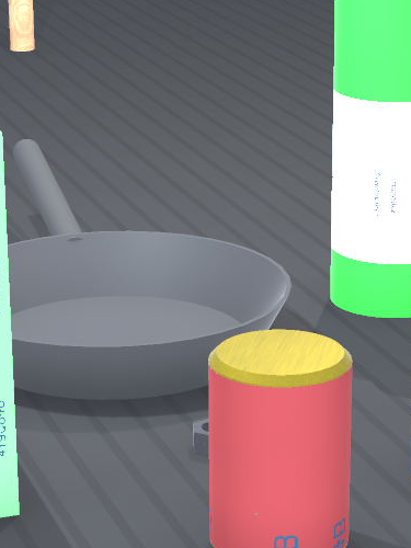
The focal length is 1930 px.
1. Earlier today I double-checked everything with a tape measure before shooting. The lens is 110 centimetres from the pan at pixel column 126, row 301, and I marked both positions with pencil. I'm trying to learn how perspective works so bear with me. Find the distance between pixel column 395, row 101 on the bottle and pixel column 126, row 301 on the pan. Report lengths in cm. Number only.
19.2
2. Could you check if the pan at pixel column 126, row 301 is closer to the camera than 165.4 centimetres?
yes
